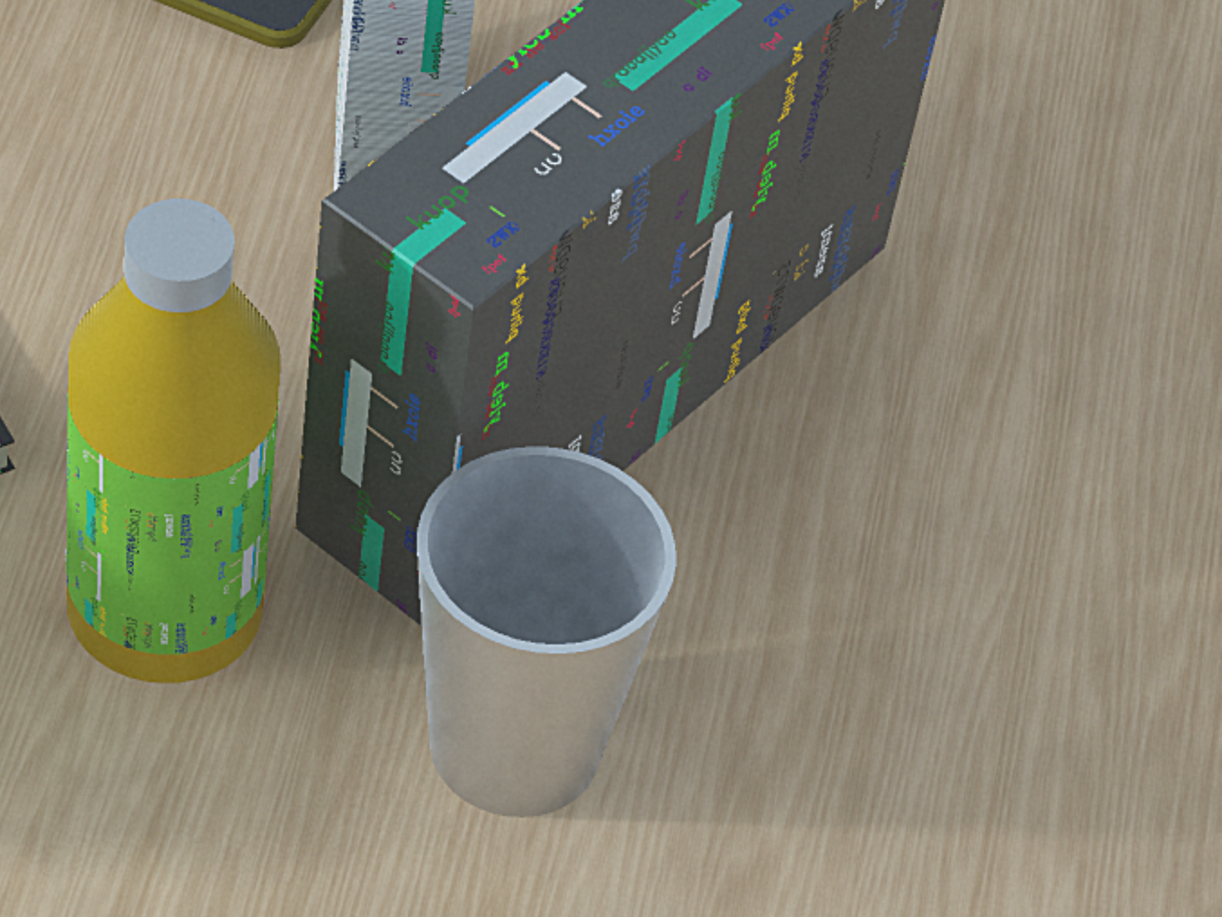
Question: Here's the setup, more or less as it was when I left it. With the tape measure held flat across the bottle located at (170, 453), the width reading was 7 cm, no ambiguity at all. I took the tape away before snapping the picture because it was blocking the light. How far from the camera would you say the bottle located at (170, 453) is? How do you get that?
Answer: Physical size = 7.0 cm (given)
Edges: (68, 437), (275, 444)
Size in pixels = sqrt((275 - 68)**2 + (444 - 437)**2) = 207 px
Focal length ~ 4080 px
Depth = focal length * physical size / size in pixels = 4080 * 7.0 / 207 = 138.0 cm
